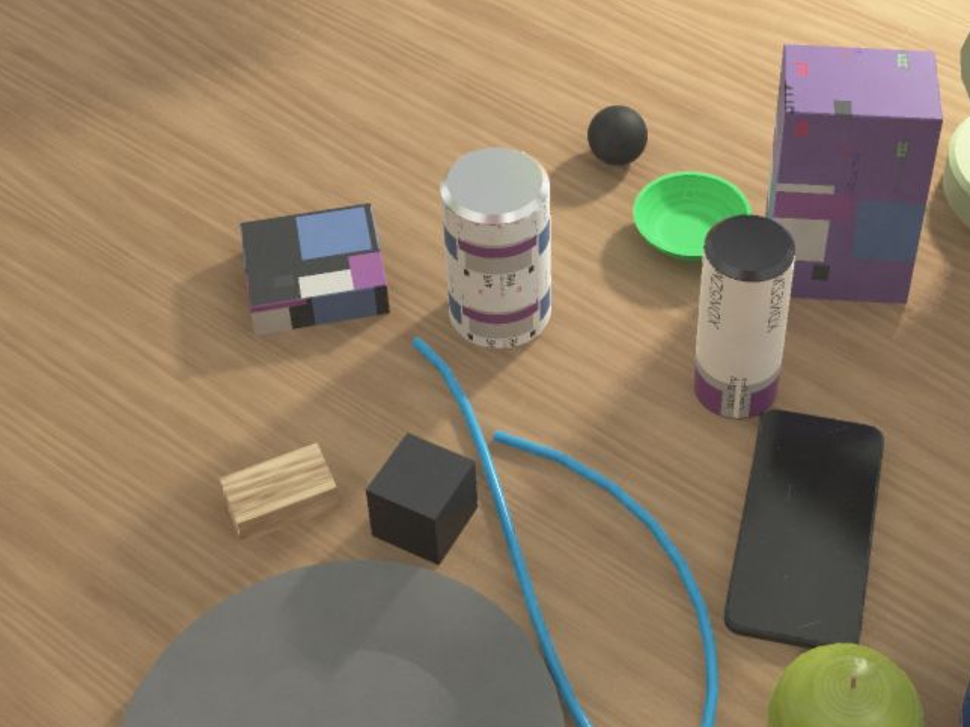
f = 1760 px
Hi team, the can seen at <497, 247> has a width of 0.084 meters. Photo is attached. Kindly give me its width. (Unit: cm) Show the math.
Physical span: about 8.4 cm, as given
No estimate is needed, so the answer is 8.4 cm.
